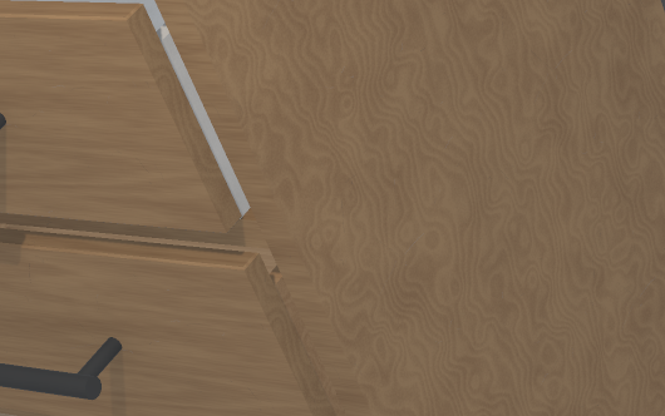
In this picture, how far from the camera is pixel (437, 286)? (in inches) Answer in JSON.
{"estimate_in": 47}
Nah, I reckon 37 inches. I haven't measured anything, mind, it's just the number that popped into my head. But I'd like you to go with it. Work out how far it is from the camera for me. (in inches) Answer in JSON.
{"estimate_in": 47}
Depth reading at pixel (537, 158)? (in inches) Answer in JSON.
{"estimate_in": 49.2}
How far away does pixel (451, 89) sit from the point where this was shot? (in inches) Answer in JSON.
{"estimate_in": 46.9}
